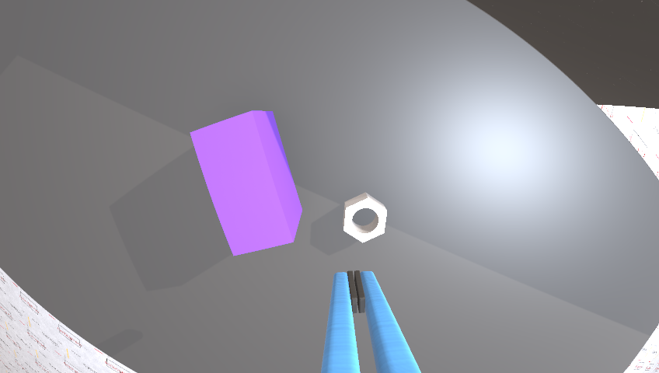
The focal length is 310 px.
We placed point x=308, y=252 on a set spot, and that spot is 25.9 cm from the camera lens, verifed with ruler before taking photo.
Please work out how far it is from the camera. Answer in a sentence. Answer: I'll go with the given 25.9 cm.
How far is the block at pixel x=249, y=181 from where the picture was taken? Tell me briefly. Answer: 17.8 cm from the camera.
